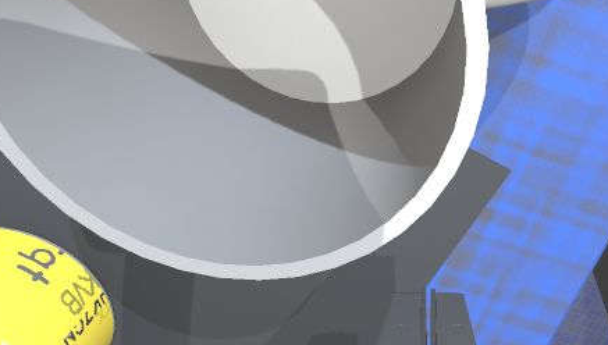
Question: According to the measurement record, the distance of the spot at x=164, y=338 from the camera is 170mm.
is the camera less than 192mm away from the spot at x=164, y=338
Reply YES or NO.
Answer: YES.

